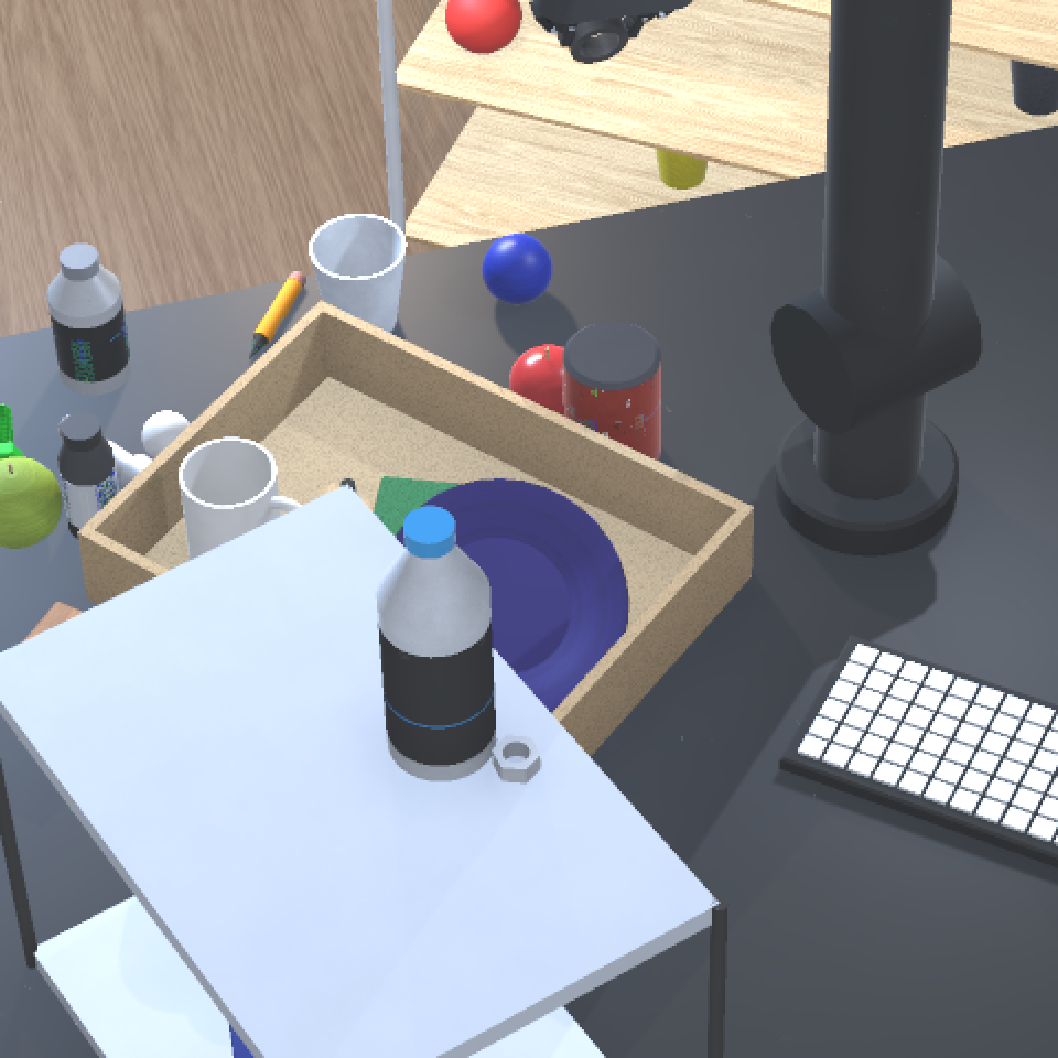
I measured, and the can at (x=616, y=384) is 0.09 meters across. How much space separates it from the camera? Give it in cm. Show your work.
Real size ≈ 9.0 cm (your figure)
Edges: (565, 391), (660, 391)
Apparent size = 660 - 565 = 95 px
Focal length ≈ 3700 px
Distance from the camera = focal length · real size / apparent size = 3700 · 9.0 / 95 = 350.5 cm
